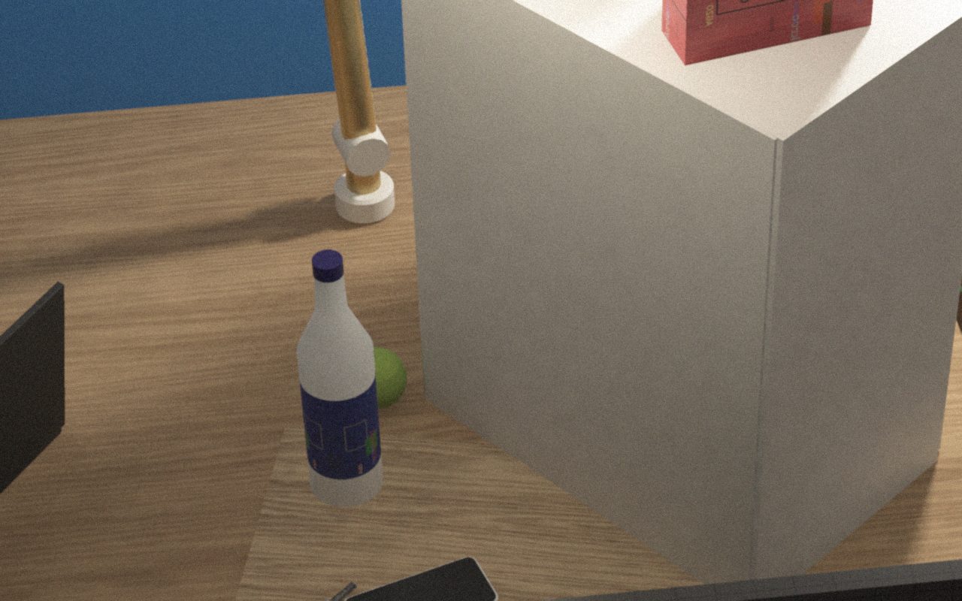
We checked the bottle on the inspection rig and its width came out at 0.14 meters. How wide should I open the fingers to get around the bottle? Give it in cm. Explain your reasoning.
True size = 14.0 cm (your figure)
So the width is 14.0 cm.
